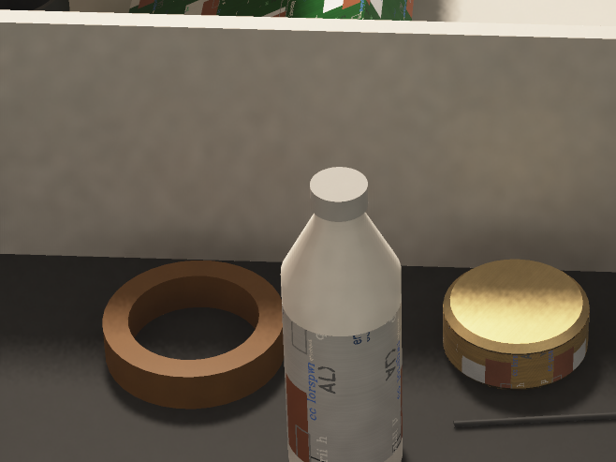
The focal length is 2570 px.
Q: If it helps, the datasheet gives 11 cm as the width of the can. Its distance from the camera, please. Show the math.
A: Physical span = 11.0 cm (from the question)
Endpoints: (443, 324), (588, 324)
Span in pixels = 588 - 443 = 145 px
Depth = focal length · physical span / span in pixels = 2570 · 11.0 / 145 = 195.0 cm
